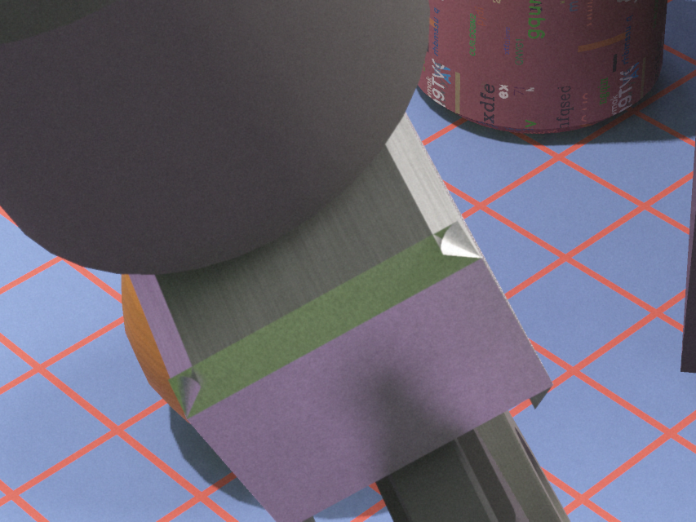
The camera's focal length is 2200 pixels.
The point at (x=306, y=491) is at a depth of 28.6cm.
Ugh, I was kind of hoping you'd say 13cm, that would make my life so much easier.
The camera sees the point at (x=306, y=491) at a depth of 28.6cm.
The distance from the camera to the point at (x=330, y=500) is 28.9cm.
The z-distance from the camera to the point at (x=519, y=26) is 61.5cm.
